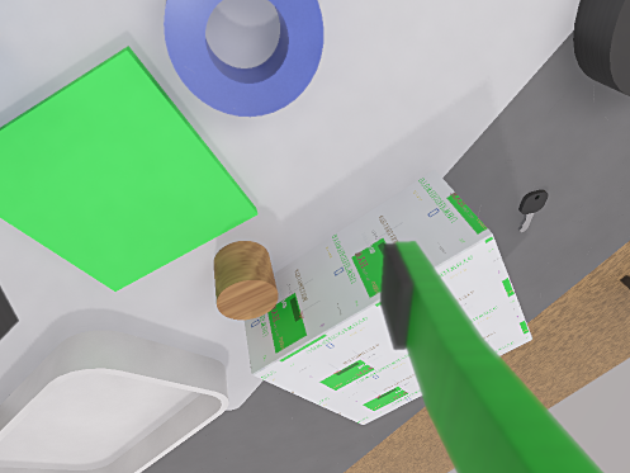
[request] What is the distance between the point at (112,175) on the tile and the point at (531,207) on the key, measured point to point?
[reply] roughly 11 inches
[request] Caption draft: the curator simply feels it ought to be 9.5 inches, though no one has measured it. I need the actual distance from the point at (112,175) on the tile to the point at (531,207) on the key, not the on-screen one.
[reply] roughly 11 inches
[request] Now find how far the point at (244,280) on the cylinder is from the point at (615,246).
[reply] roughly 14.1 inches
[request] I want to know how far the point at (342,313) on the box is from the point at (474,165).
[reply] roughly 5.1 inches
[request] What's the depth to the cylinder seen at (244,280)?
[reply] roughly 8.3 inches
